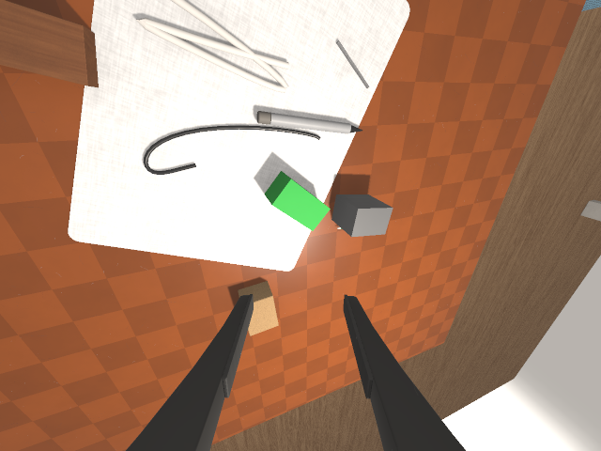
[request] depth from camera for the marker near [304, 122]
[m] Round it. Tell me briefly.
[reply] The marker near [304, 122] is at a depth of 0.29 m.
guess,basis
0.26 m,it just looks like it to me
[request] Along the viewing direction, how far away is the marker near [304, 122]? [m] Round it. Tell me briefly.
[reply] The depth of the marker near [304, 122] is 0.29 m.
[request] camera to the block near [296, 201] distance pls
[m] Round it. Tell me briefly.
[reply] The distance from the camera to the block near [296, 201] is 0.3 m.
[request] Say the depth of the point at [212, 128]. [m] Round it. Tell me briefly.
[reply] The distance from the camera to the point at [212, 128] is 0.26 m.
